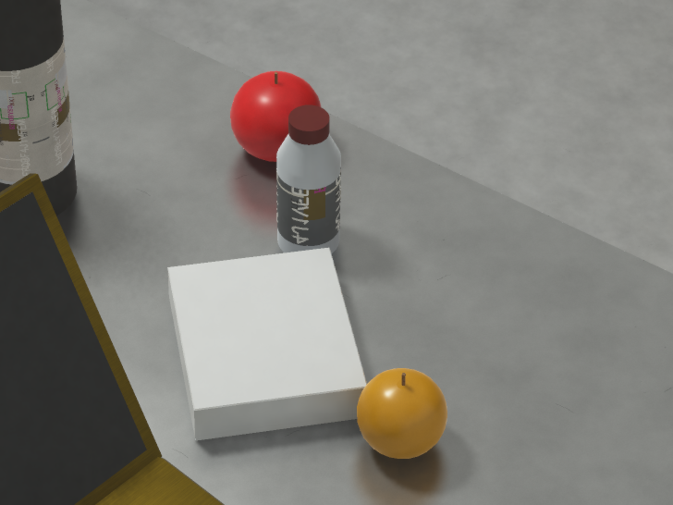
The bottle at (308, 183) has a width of 0.05 m.
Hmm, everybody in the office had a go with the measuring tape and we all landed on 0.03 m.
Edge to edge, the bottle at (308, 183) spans 0.03 m.
